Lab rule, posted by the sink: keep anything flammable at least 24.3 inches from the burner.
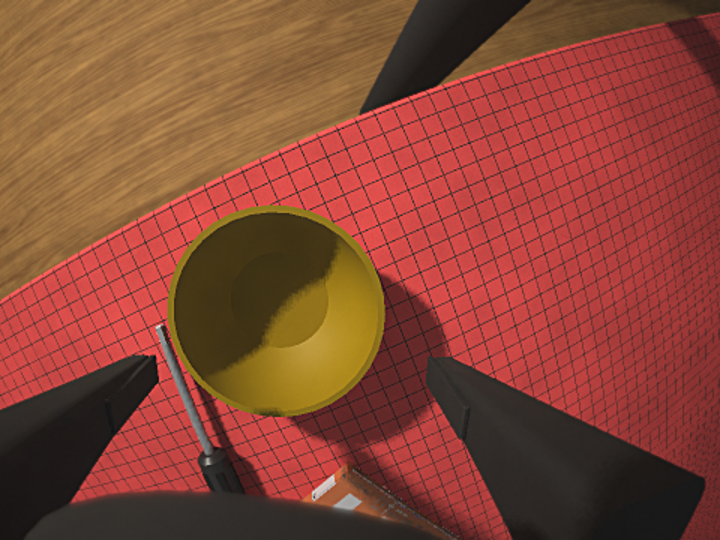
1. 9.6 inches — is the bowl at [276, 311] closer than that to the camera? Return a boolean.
true
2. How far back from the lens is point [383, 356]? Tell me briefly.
The z-distance from the camera to point [383, 356] is 8.7 inches.
